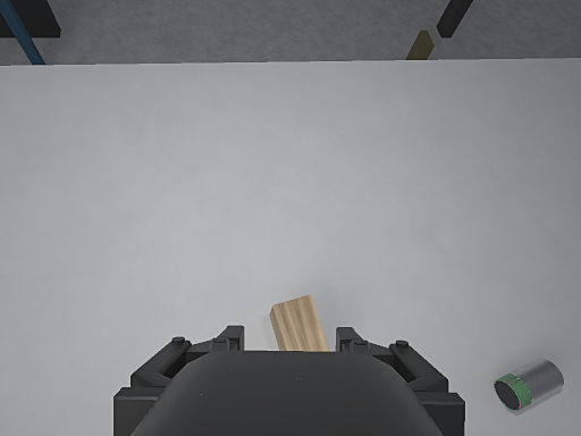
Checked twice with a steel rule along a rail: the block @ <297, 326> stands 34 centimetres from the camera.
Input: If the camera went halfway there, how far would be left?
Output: 17 centimetres
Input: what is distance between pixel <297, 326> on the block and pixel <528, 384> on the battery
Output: roughly 23.4 centimetres
